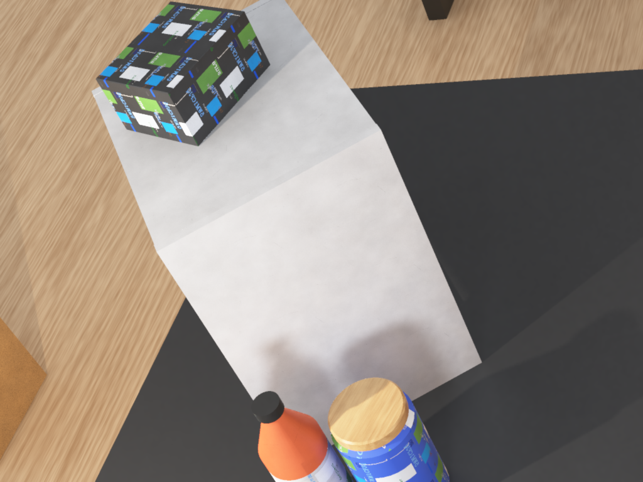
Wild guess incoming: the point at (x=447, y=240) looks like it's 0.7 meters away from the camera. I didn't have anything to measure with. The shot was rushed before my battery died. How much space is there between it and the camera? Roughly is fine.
roughly 1.6 meters
